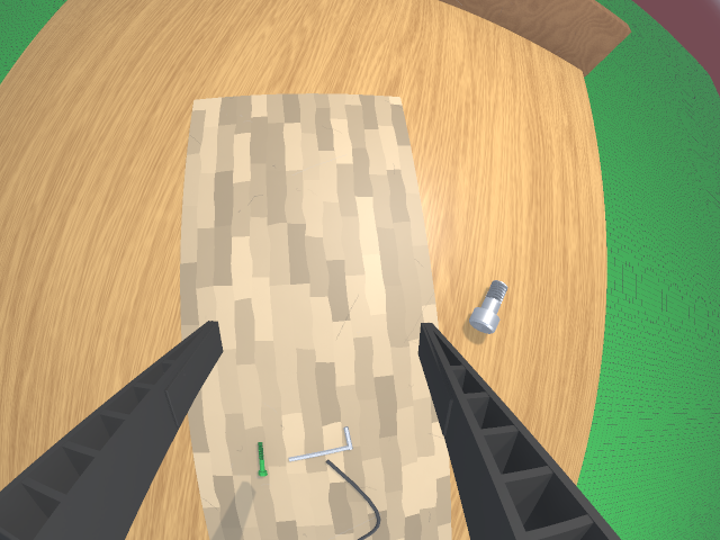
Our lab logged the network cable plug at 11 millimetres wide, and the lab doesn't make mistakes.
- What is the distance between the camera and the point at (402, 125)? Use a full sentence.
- The z-distance from the camera to the point at (402, 125) is 329 millimetres.
